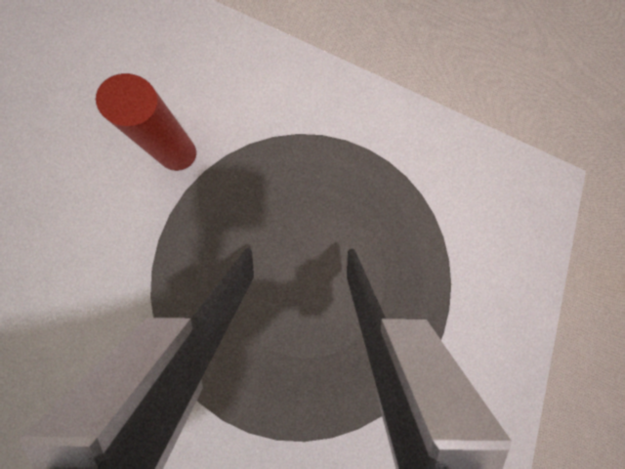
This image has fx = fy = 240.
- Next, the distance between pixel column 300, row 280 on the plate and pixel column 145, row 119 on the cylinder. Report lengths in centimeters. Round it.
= 14
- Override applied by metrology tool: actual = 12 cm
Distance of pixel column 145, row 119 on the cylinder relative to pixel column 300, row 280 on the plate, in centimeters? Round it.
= 12
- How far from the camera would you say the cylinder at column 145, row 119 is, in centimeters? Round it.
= 11
